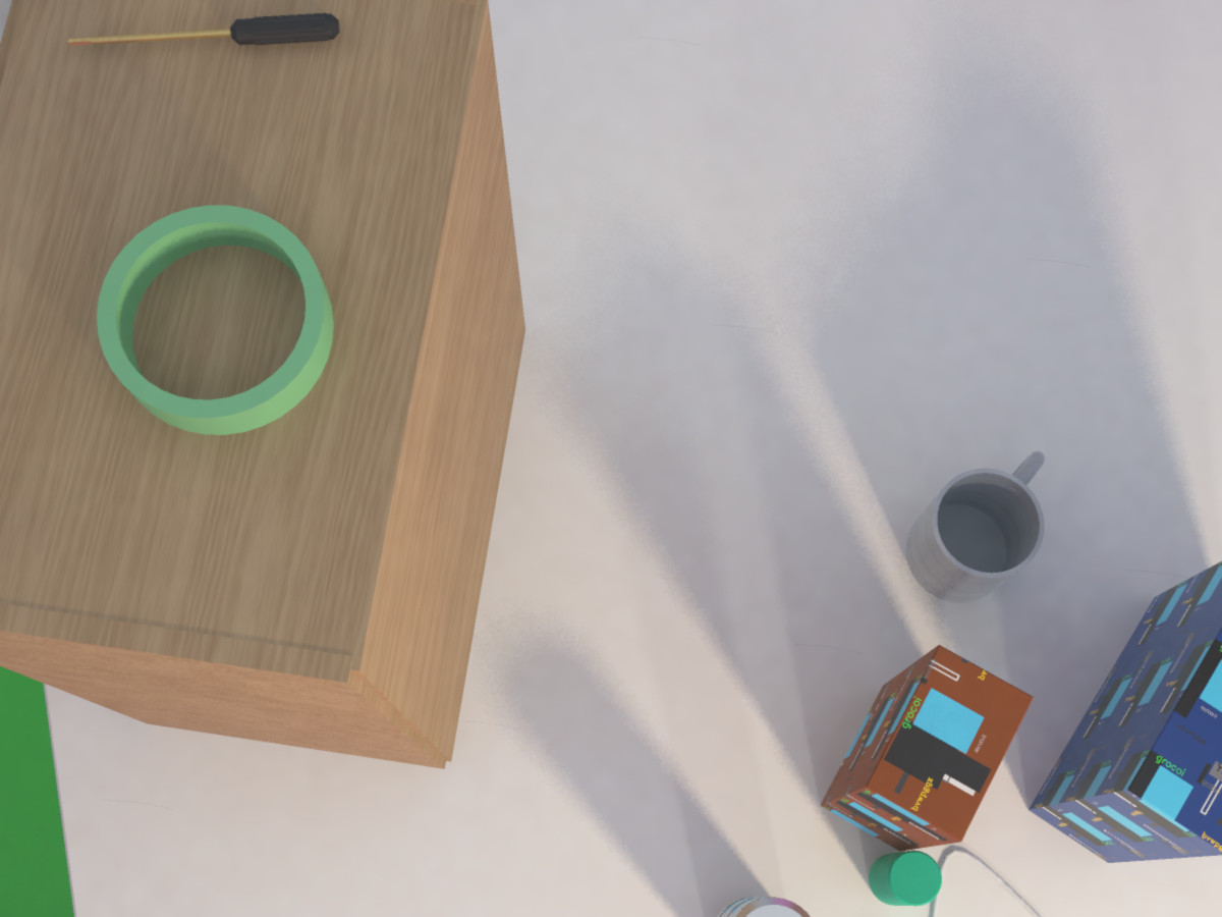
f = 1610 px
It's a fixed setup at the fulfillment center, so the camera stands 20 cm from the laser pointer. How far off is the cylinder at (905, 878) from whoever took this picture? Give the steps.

Actual size ≈ 3.1 cm
Edge pixels: (905, 852), (905, 905)
Size in the image = 905 − 852 = 53 px
Depth = focal length × actual size ÷ size in the image = 1610 × 3.1 ÷ 53 = 94.2 cm
